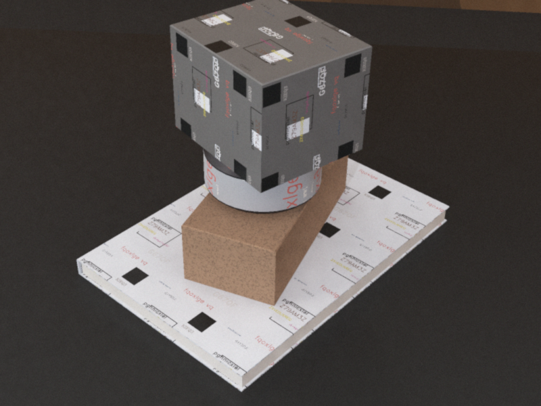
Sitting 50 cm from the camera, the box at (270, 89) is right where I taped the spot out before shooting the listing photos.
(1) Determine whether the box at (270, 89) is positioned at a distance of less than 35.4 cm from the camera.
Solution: No
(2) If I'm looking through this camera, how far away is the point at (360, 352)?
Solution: Approx. 56.7 cm
